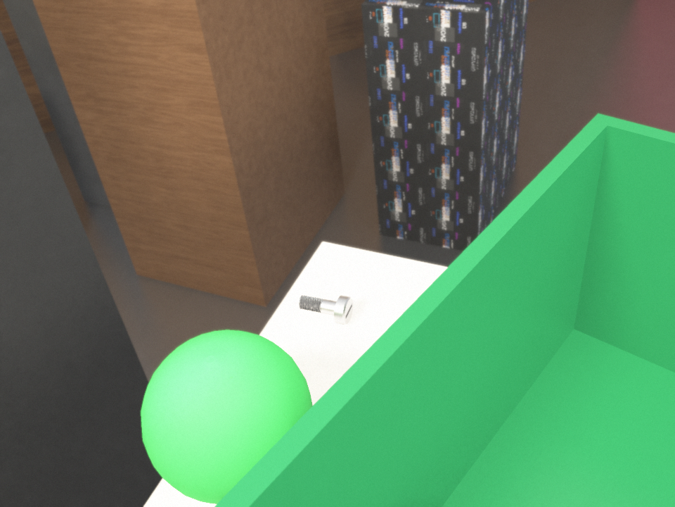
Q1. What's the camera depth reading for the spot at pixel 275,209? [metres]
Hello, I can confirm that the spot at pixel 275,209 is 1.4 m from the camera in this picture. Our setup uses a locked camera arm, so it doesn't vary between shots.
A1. Seen from the camera, the spot at pixel 275,209 lies at a depth of 1.4 metres.

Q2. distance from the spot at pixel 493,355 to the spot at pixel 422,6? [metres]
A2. From the spot at pixel 493,355 to the spot at pixel 422,6 it is 1.078 metres.

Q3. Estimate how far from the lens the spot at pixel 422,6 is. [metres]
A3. Seen from the camera, the spot at pixel 422,6 lies at a depth of 1.207 metres.

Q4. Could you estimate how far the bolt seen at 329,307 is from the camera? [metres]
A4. The bolt seen at 329,307 has a depth from the camera of 0.316 metres.

